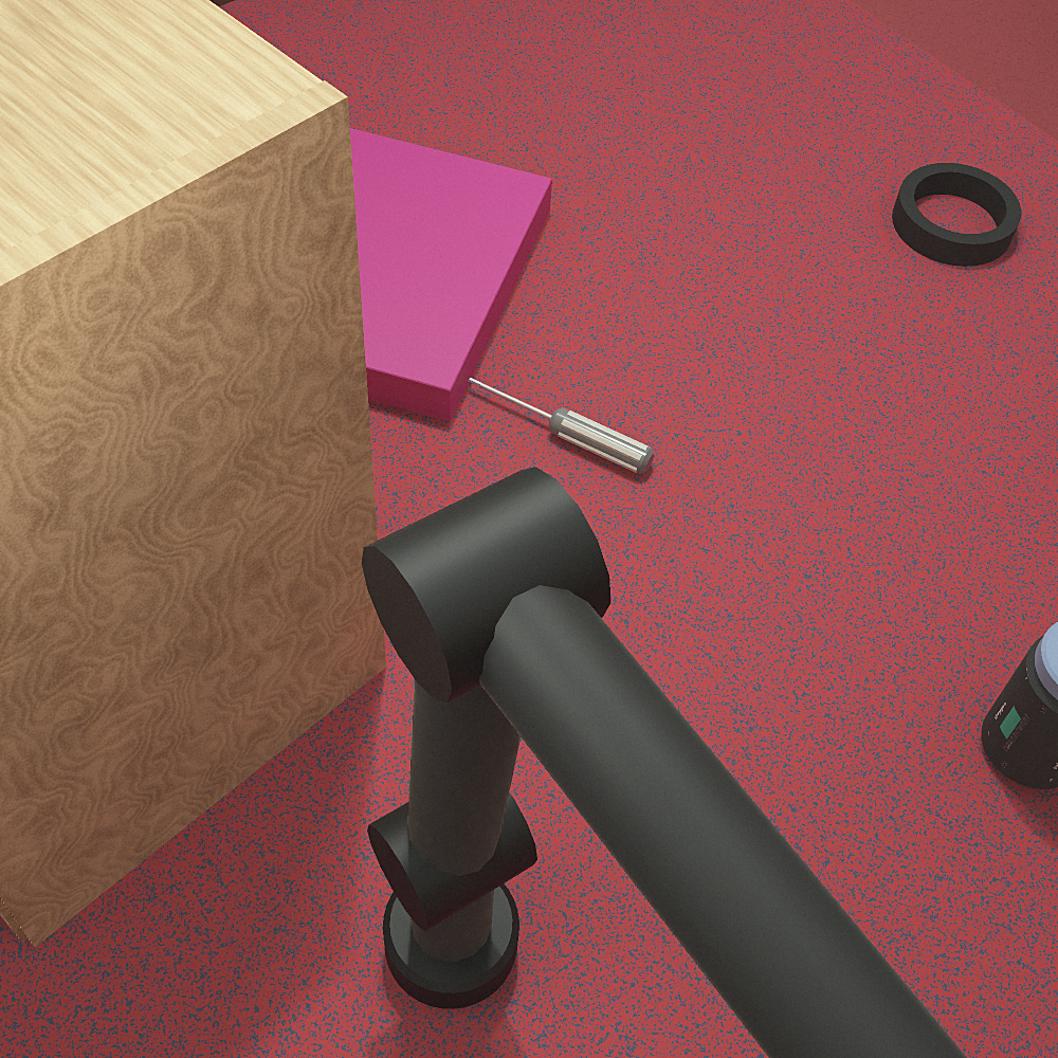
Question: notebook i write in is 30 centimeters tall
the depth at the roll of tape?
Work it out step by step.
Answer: True size ≈ 9.8 cm
Opposite edges: (897, 195), (1014, 233)
Size in pixels = √((1014 − 897)² + (233 − 195)²) = 123 px
Focal length ≈ 1390 px
Depth = focal length × true size / size in pixels = 1390 × 9.8 / 123 = 110.7 cm
